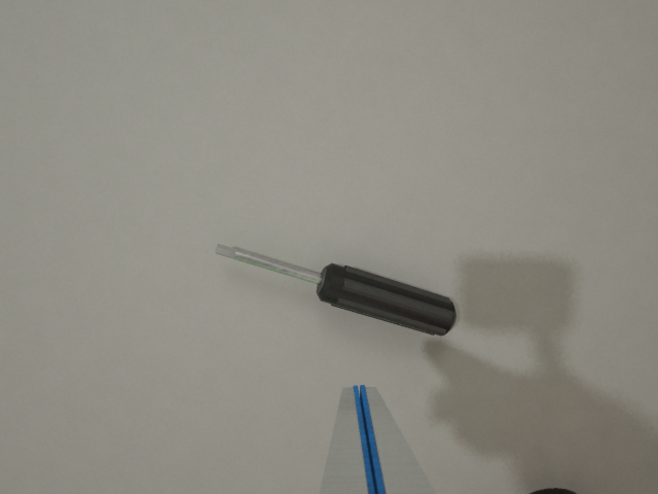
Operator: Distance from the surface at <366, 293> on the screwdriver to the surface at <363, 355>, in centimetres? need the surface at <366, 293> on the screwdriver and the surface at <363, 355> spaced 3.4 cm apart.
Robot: Roughly 5.3 centimetres.
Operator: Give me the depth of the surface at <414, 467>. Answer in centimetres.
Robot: Roughly 7.9 centimetres.
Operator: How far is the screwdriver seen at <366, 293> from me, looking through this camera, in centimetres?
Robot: Roughly 19.5 centimetres.
